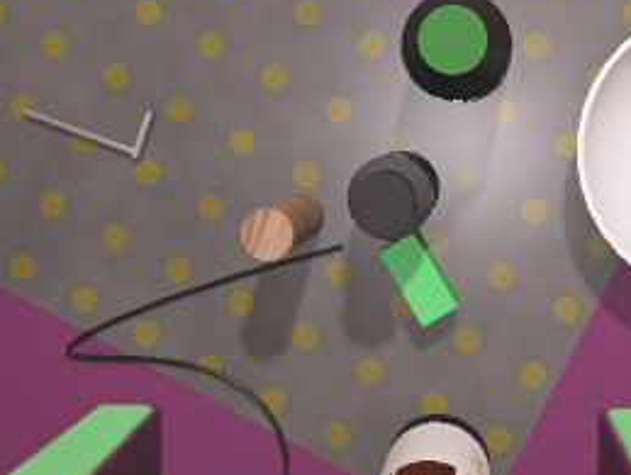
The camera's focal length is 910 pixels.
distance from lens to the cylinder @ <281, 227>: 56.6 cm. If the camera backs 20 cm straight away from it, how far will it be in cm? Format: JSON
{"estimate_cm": 76.6}

